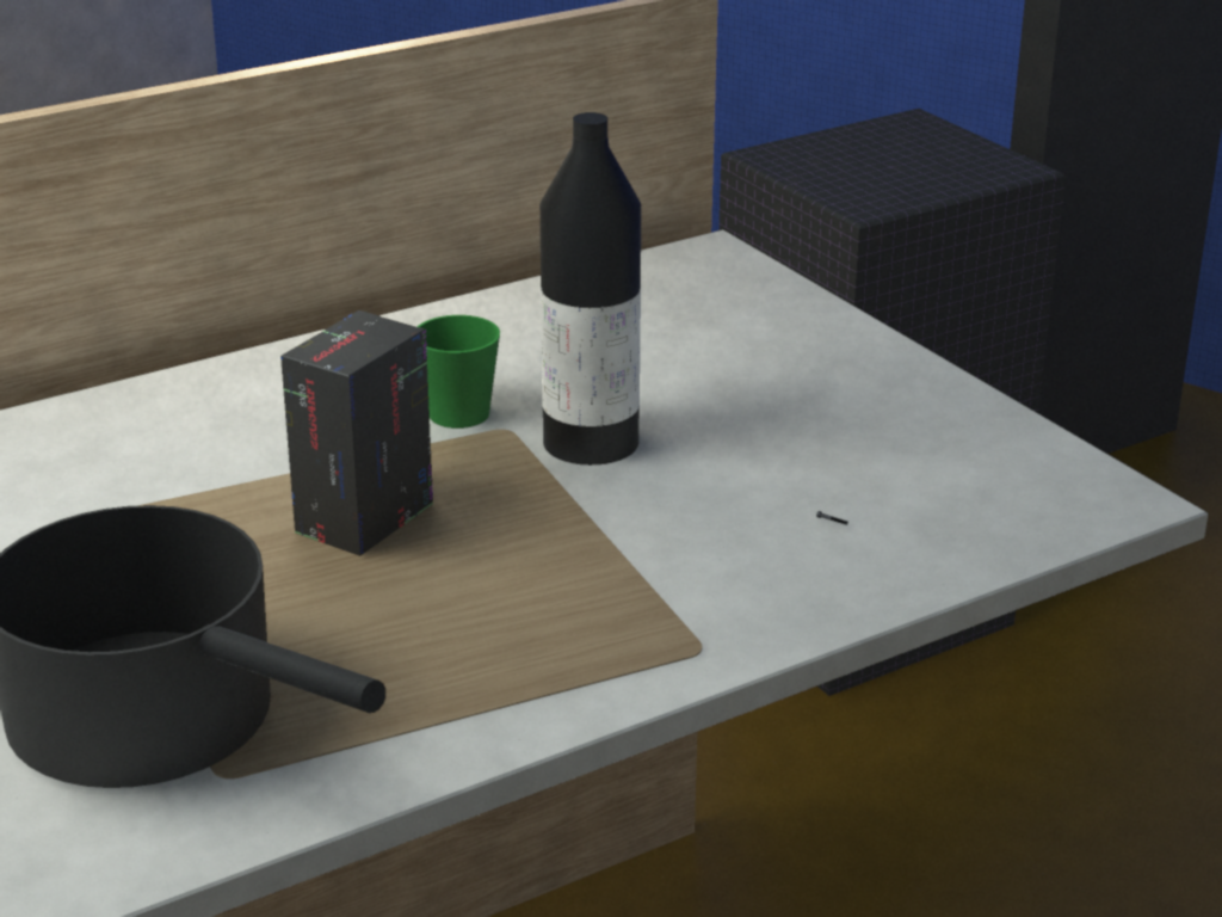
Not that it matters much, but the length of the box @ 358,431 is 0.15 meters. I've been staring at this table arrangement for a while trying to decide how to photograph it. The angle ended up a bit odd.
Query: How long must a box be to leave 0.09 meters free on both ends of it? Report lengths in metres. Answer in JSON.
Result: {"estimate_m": 0.33}
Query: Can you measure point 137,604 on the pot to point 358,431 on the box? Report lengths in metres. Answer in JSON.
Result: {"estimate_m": 0.17}
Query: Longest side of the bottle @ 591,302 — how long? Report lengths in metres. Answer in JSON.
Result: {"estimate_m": 0.24}
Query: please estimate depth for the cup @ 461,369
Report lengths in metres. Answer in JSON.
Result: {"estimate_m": 1.45}
